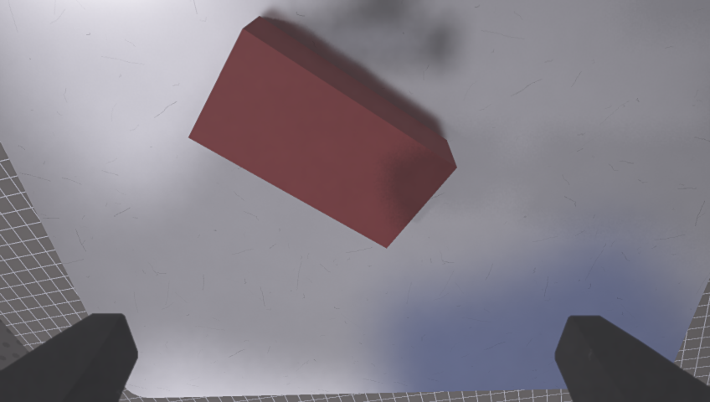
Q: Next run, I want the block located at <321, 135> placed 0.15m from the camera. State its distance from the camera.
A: The camera is 0.197m from the block located at <321, 135>.
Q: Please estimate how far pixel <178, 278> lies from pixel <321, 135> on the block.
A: They're about 0.149m apart.
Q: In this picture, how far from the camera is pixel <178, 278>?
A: About 0.282m from the camera.
